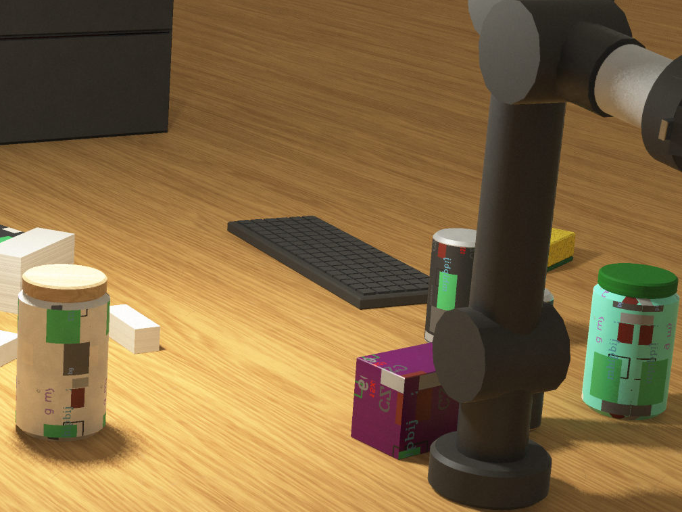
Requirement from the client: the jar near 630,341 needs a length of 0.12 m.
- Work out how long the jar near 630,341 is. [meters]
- roughly 0.15 m
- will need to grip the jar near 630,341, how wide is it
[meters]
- roughly 0.08 m
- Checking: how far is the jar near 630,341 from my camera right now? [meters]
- roughly 1.71 m
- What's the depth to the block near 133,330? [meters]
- roughly 1.84 m
